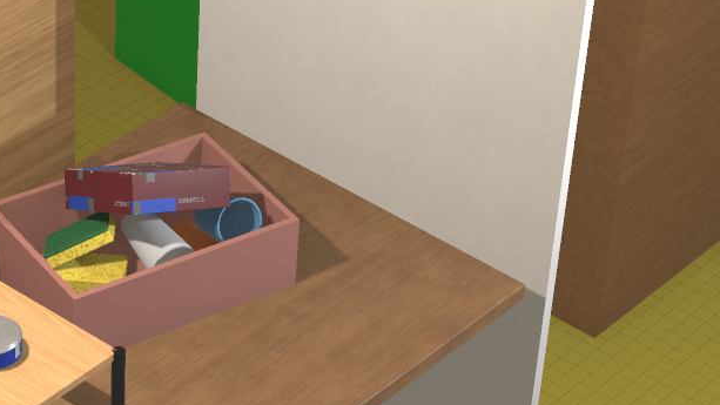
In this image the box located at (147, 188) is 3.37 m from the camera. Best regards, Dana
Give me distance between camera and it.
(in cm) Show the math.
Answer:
Depth: about 337.0 cm, as given
Answer: 337.0 cm
